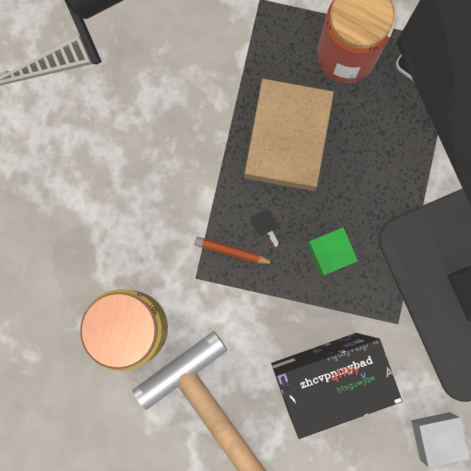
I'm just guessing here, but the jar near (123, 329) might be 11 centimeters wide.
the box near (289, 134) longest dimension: 11.3 centimeters
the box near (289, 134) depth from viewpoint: 92.6 centimeters
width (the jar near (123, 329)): 9.4 centimeters
